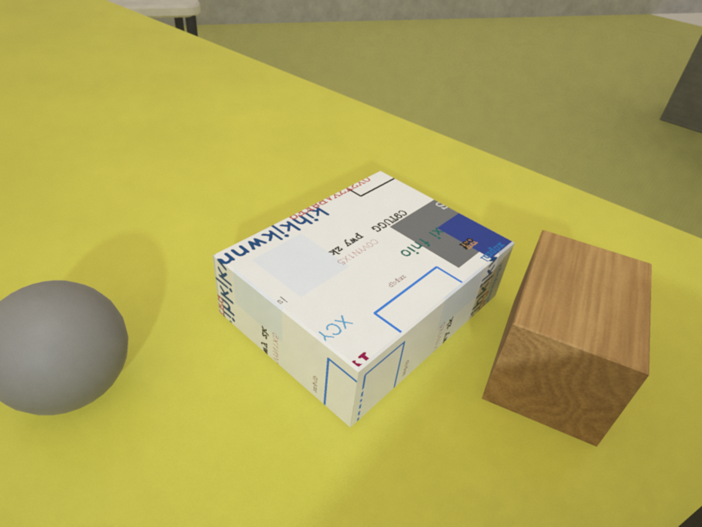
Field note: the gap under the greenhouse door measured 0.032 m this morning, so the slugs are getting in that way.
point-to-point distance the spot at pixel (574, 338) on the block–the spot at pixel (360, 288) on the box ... 0.067 m
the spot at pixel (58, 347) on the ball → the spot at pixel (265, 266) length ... 0.066 m
